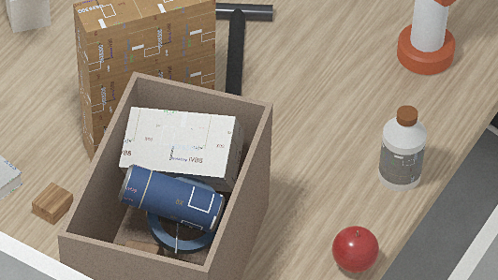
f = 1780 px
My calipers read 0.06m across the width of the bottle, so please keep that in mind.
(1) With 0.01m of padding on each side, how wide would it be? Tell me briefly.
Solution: Going by the figure you gave, it's 0.08m.
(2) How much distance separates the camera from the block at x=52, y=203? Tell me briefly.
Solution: That's 2.5m.
